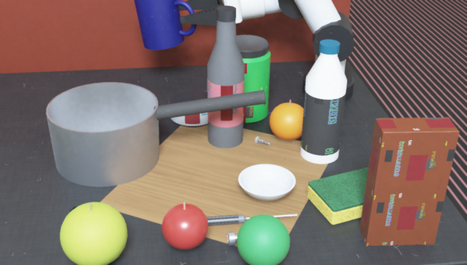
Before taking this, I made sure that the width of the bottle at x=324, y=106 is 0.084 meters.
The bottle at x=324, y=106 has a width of 0.084 meters.
